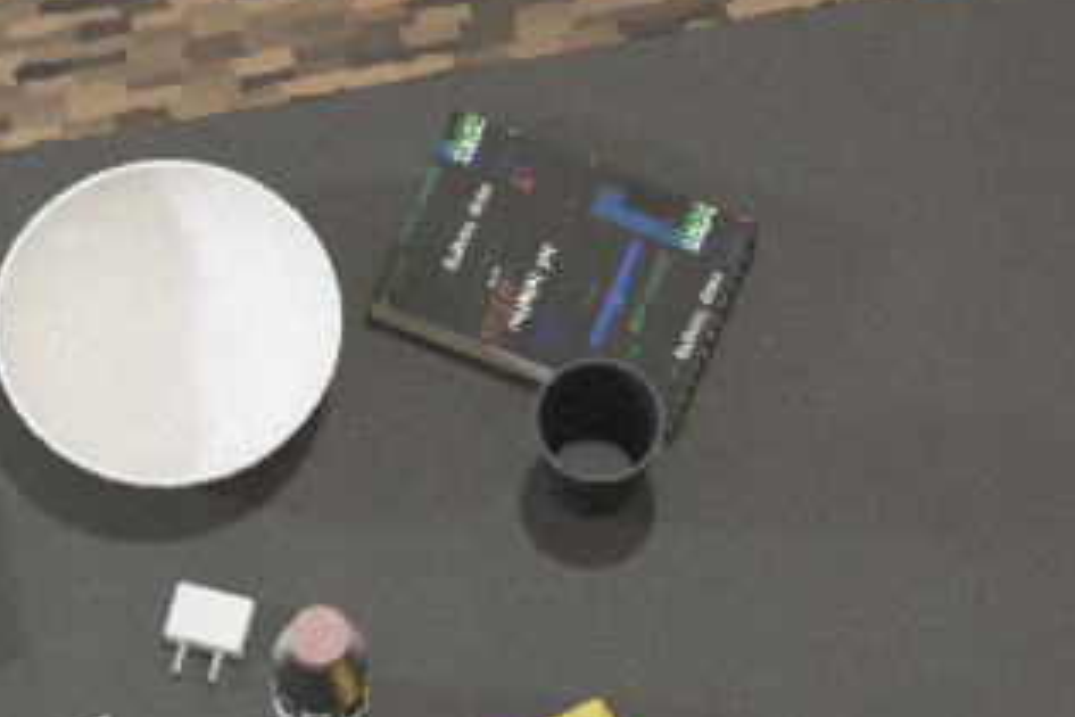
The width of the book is 0.17 m.
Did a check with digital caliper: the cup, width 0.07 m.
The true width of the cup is 0.07 m.
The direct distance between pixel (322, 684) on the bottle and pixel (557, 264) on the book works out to 0.32 m.
